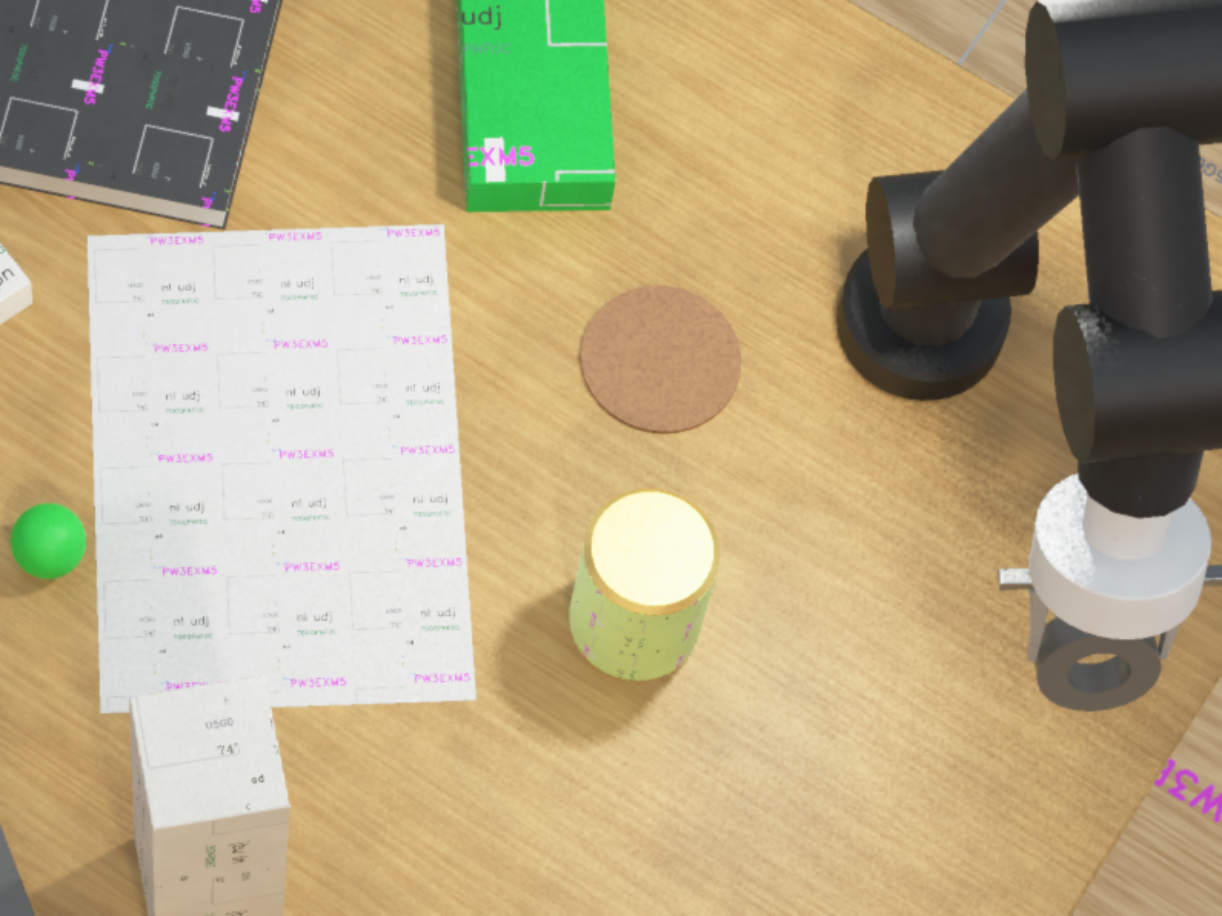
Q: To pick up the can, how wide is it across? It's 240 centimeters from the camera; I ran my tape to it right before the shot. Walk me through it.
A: Distance from the camera: about 240.0 cm (your figure)
Opposite edges: (578, 568), (708, 600)
Apparent size = sqrt((708 - 578)^2 + (600 - 568)^2) = 134 px
Focal length: about 4360 px
True size = distance from the camera * apparent size / focal length = 240.0 * 134 / 4360 = 7.4 cm
